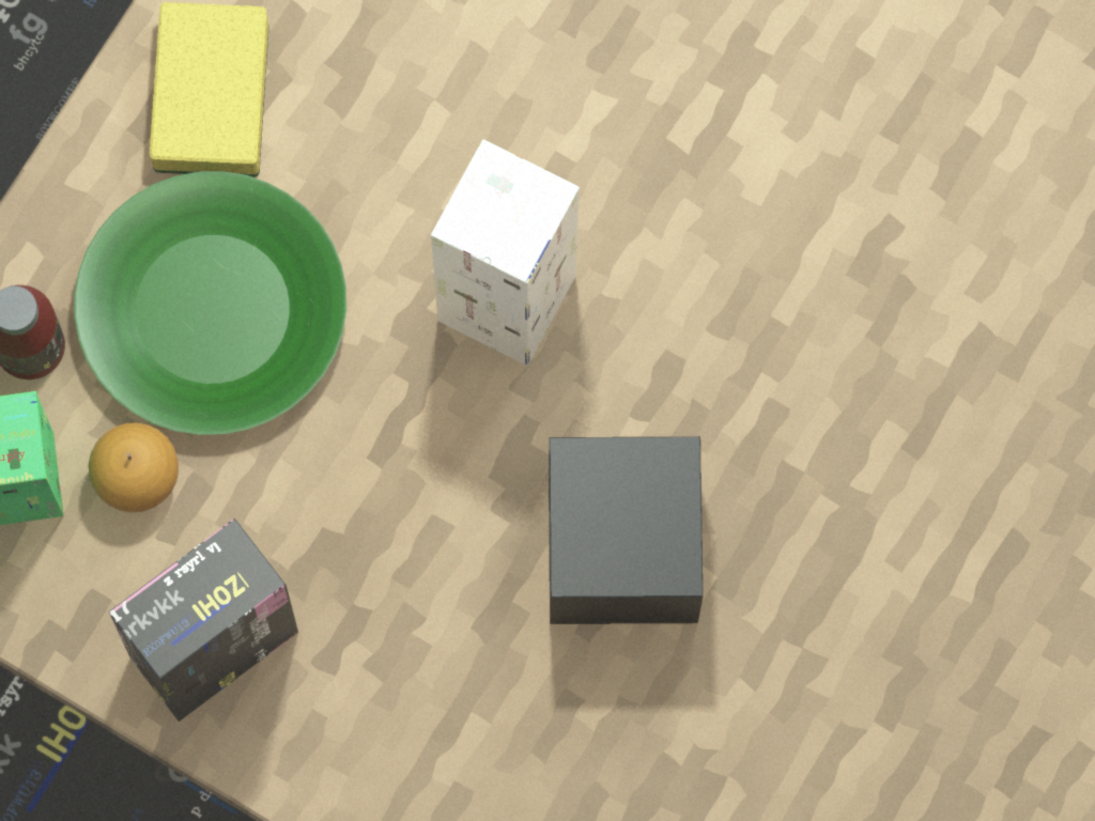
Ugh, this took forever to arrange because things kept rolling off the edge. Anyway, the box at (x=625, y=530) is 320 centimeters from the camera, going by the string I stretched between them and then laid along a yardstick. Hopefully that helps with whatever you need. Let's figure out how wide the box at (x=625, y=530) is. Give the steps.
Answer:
Depth ≈ 320.0 cm (from the question)
Edge pixels: (548, 531), (701, 529)
Apparent size = sqrt((701 - 548)^2 + (531 - 529)^2) = 153 px
Focal length ≈ 4490 px
Actual size = depth * apparent size / focal length = 320.0 * 153 / 4490 = 10.9 cm
